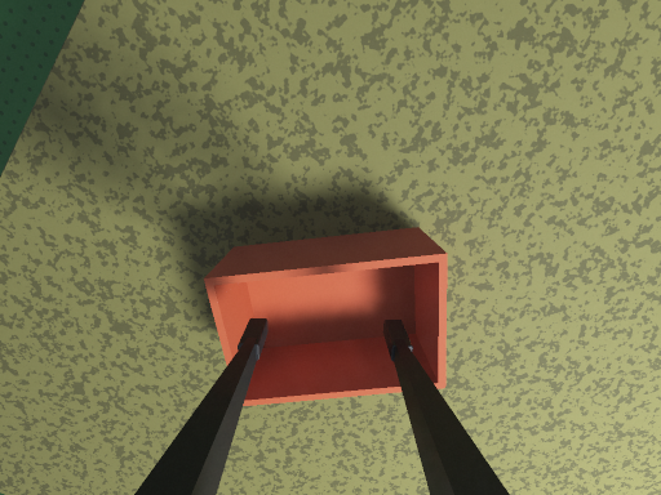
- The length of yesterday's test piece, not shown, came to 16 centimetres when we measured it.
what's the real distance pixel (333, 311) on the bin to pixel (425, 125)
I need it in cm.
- About 15.9 cm.
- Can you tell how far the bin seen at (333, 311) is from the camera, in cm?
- 25.5 cm or so.
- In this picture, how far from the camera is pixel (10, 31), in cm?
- It's roughly 76.4 cm from the lens.
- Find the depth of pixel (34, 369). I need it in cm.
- It's about 27.6 cm away.
